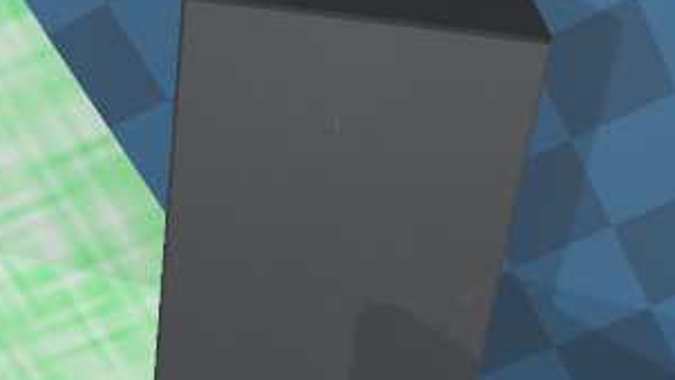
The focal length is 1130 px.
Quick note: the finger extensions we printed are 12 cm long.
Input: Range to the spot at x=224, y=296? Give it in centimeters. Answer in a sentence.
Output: It's about 22.3 centimeters away.
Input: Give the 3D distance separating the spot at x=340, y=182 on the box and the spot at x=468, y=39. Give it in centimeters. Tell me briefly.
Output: Around 3.6 centimeters.
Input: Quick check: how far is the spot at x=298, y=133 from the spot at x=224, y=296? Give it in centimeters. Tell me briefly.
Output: Just about 3.8 centimeters.
